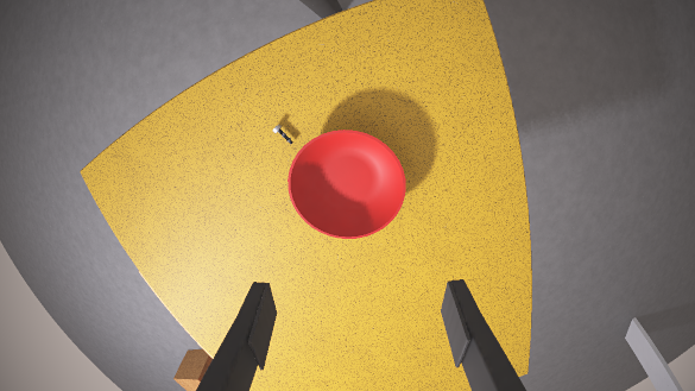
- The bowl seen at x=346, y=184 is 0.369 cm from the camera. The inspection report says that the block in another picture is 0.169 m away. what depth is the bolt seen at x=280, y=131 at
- 0.343 m
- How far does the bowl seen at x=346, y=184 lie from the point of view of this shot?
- I think there's been a mix-up: it looks like 0.369 m, not 0.369 cm.
